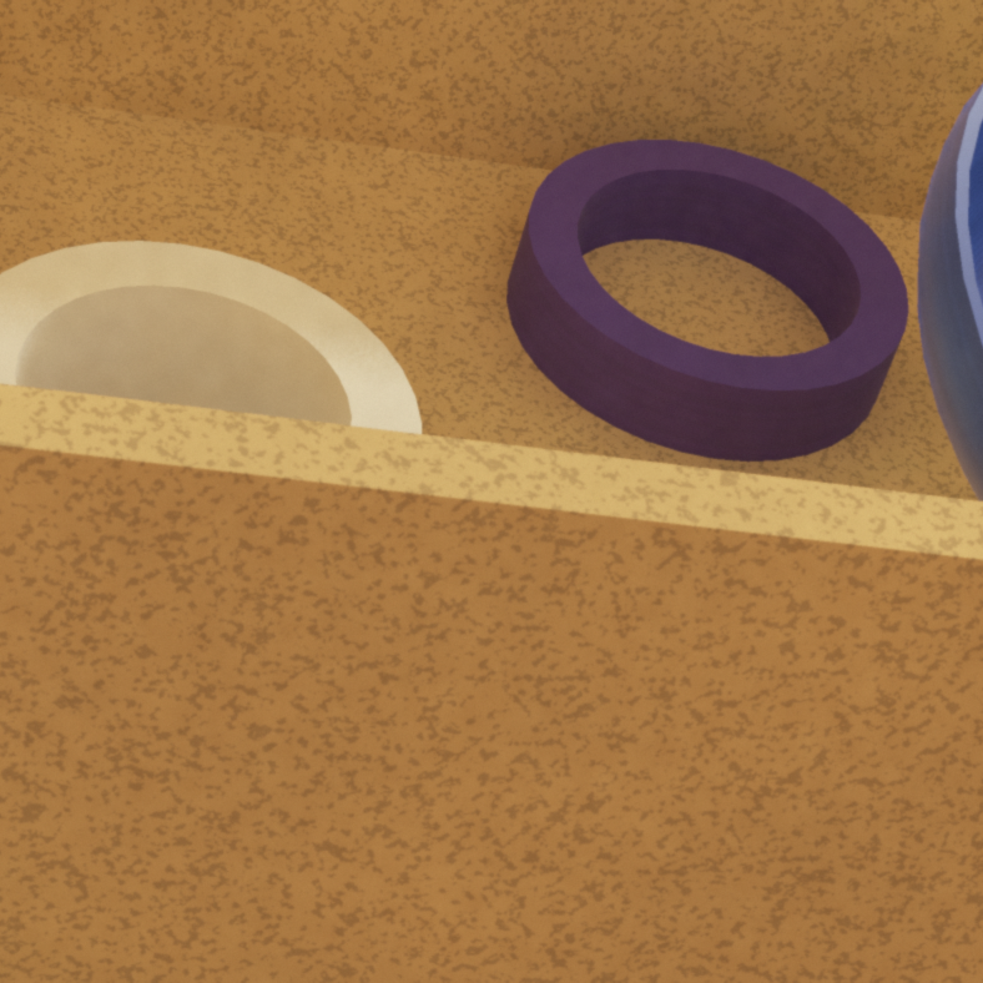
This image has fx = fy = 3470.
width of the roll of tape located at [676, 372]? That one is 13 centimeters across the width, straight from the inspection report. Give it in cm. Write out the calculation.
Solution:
Real size ≈ 13.0 cm (your figure)
Answer: 13.0 cm
